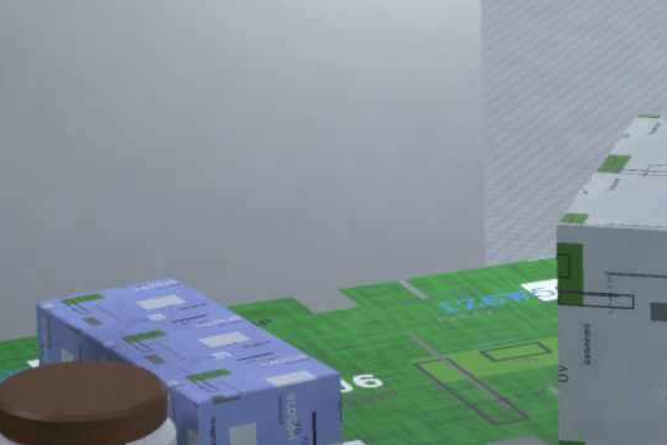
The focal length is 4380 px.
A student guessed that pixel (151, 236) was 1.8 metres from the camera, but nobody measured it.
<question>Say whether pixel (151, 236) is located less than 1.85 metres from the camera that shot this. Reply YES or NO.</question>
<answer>NO</answer>
